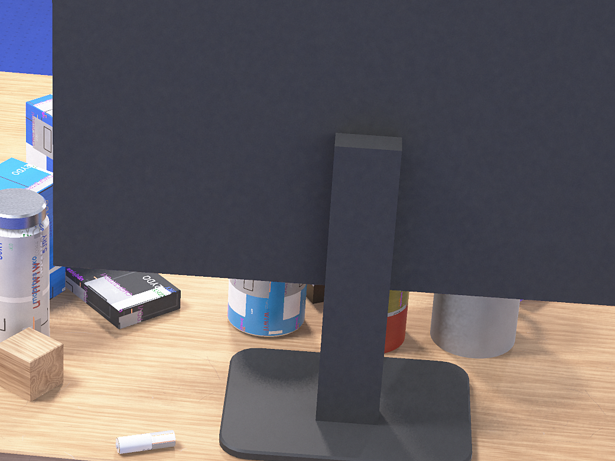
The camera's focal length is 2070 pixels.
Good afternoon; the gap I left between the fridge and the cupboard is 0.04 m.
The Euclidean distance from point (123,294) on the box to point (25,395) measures 0.17 m.
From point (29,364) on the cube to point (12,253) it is 0.1 m.
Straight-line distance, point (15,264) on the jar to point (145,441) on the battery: 0.21 m.
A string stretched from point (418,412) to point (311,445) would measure 0.11 m.
